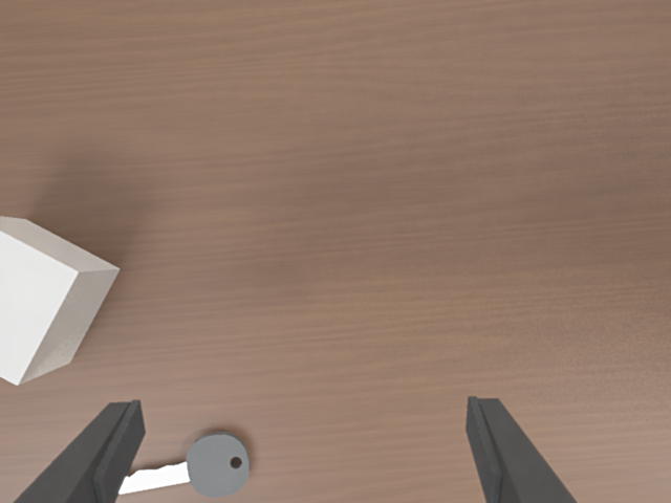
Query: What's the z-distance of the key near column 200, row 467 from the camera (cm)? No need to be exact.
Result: 20 centimeters.
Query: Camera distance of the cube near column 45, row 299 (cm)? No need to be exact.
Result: 17 centimeters.
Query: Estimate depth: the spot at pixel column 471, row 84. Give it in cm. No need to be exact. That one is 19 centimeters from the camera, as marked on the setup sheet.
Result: 19 centimeters.
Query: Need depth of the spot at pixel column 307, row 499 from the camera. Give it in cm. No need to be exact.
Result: 19 centimeters.
